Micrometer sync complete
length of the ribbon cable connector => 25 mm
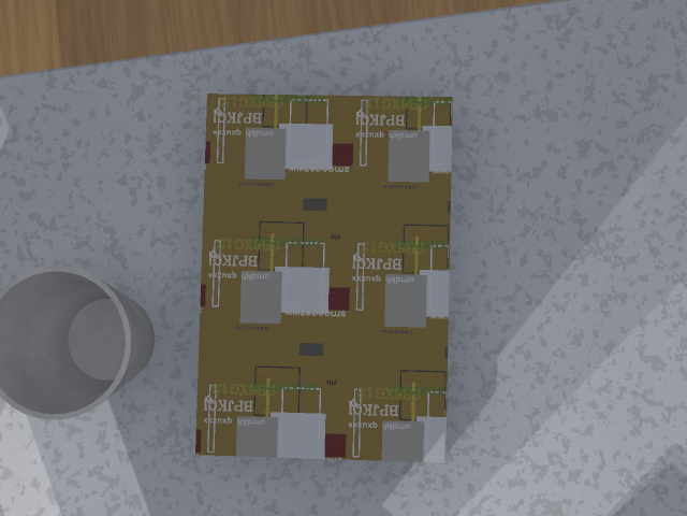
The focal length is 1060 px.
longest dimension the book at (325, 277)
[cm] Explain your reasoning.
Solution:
Depth ≈ 62.7 cm
Opposite edges: (320, 458), (327, 96)
Size in the image = √((327 - 320)² + (458 - 96)²) = 362 px
True size = depth × size in the image / focal length = 62.7 × 362 / 1060 = 21.4 cm
